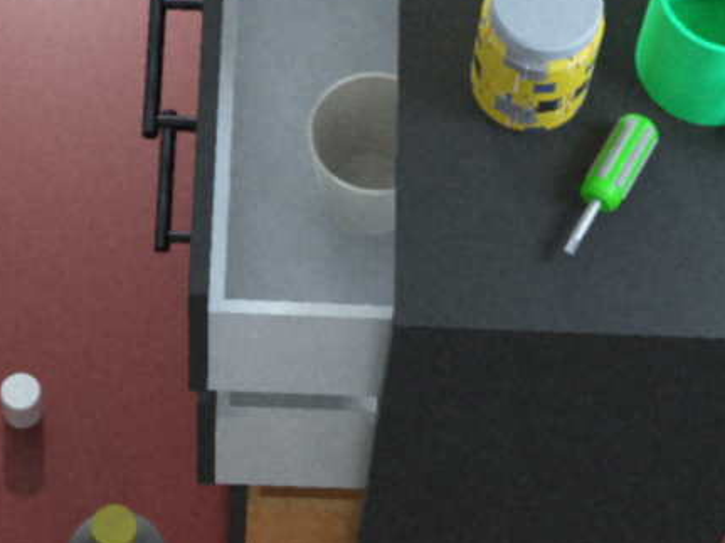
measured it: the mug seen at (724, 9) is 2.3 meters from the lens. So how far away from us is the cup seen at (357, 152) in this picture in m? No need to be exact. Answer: 2.5 meters
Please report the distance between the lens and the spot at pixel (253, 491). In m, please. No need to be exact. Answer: 2.7 meters
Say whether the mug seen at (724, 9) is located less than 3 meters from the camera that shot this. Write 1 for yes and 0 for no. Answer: 1
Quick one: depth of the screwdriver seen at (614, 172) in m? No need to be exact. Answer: 2.2 meters
